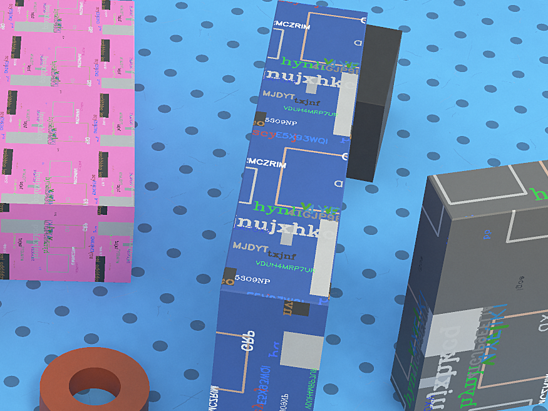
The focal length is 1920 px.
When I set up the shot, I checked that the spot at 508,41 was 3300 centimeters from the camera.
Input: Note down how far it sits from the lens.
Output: Roughly 152.4 centimeters. The 3300 centimeters figure must have the wrong number or unit.
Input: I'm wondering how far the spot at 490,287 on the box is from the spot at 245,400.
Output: ~18.2 centimeters.
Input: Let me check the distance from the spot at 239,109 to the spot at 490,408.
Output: ~33.4 centimeters.
